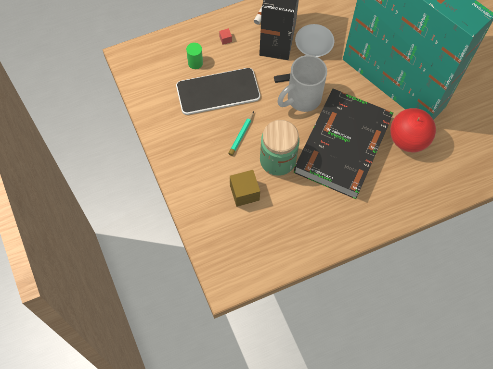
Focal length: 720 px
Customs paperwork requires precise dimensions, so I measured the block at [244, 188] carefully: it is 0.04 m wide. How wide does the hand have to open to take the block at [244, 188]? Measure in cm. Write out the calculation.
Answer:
Actual size = 4.0 cm, as given
There's nothing to calculate: the width is 4.0 cm.
